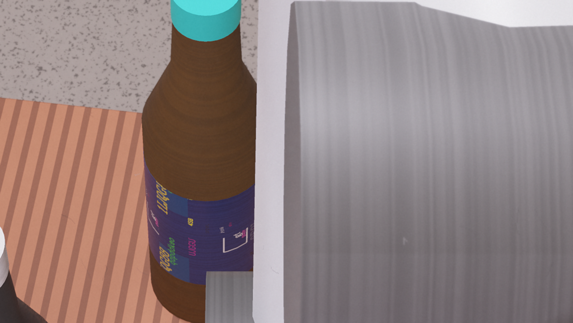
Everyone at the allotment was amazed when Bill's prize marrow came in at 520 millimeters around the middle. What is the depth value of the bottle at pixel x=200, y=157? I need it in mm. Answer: 798 millimeters.
